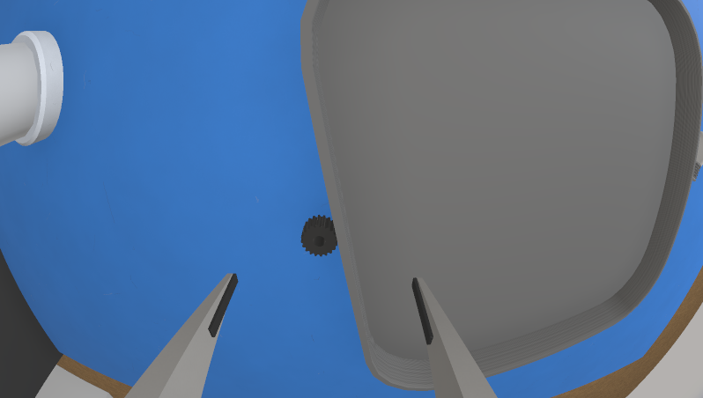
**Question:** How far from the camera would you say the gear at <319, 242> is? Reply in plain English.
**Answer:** 6 in, roughly.

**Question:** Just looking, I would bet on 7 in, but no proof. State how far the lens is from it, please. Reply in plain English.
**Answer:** Its depth is about 6 in.

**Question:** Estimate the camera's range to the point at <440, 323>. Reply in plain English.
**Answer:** The depth is 4 in.

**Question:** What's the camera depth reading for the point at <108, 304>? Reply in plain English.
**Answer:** Looks like 8 in.

